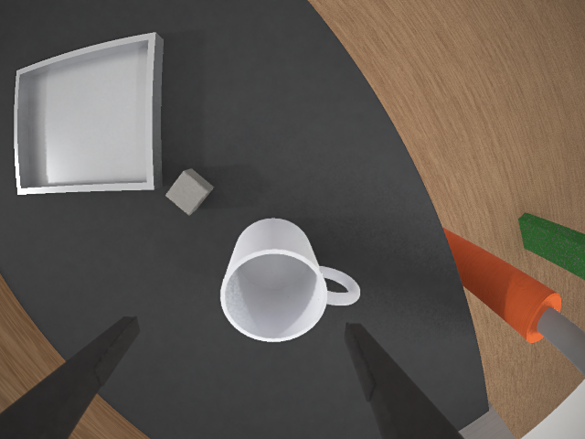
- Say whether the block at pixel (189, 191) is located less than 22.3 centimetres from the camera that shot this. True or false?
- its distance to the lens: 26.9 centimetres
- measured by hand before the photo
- False.
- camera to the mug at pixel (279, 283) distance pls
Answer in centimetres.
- 32.9 centimetres.
